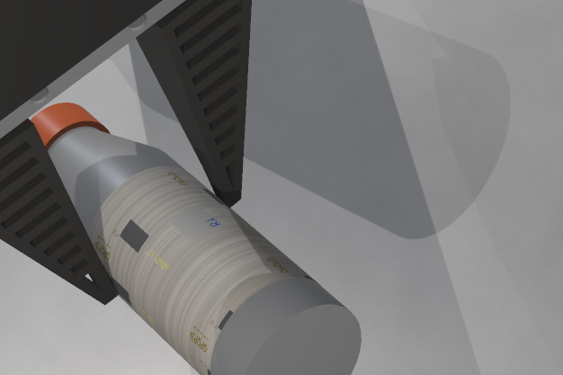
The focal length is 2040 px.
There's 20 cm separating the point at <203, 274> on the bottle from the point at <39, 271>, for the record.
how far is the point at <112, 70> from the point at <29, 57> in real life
About 24 cm
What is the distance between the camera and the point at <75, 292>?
About 63 cm
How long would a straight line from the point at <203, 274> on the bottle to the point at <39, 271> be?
20 cm
